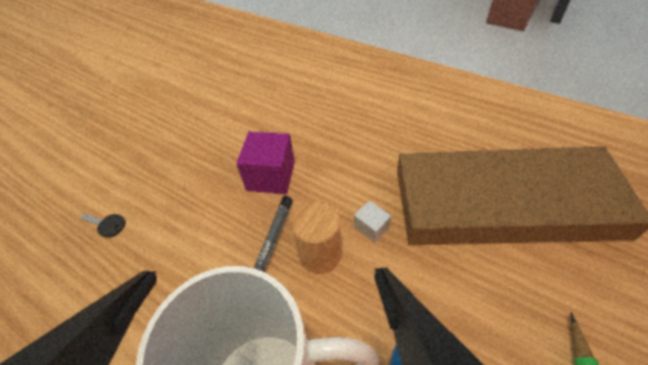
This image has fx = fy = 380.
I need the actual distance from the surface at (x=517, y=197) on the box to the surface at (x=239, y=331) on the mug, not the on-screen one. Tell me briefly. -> Straight line: 243 mm.
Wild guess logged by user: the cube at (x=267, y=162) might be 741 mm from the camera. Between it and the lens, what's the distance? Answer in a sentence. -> It's about 342 mm away.
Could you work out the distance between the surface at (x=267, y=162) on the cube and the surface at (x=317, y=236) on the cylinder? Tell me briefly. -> About 97 mm, straight-line.
